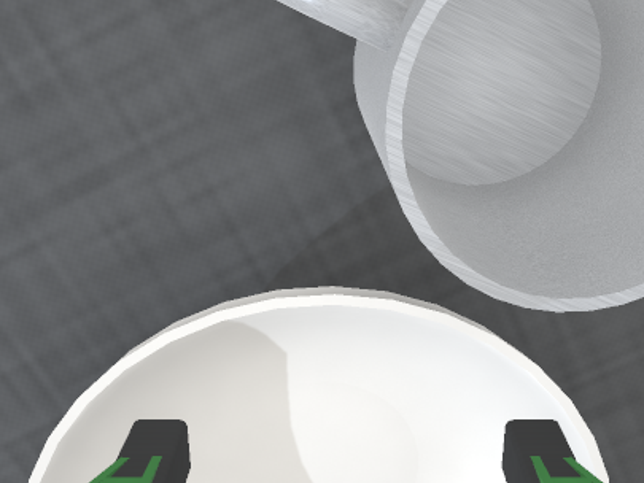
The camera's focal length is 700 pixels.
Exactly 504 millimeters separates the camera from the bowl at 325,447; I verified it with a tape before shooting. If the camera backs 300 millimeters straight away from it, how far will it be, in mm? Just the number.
804

